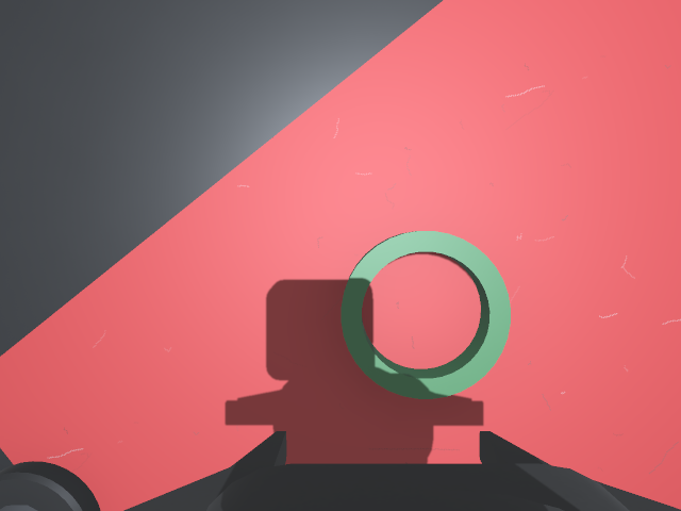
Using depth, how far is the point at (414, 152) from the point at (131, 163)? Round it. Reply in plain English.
The distance is about 18 centimeters.

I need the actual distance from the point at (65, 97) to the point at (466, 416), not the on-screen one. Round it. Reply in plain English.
33 centimeters or so.

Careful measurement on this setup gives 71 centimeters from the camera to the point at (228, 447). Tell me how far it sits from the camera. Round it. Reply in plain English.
The stated value is 71 centimeters.

